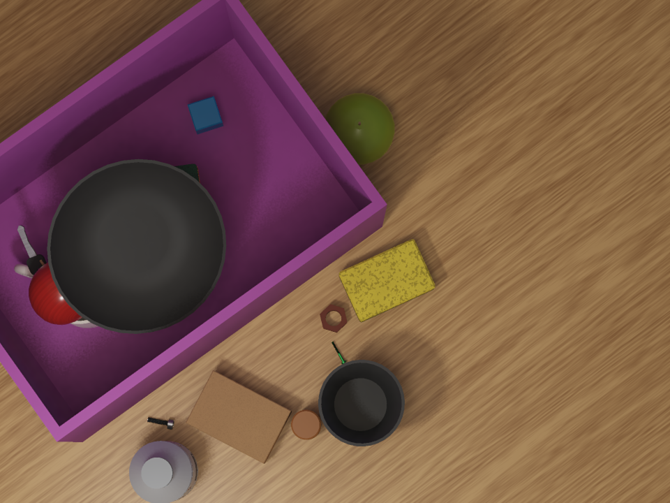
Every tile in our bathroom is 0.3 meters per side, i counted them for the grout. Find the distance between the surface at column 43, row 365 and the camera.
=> ~2.4 meters.
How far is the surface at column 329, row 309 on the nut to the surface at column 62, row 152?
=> ~0.3 meters.
